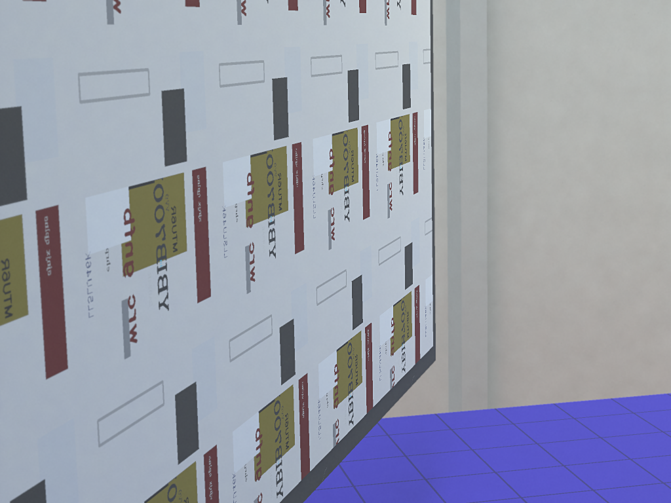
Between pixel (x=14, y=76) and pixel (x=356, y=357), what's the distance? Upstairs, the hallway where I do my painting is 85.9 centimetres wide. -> 31.6 centimetres
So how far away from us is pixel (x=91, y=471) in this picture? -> 35.6 centimetres
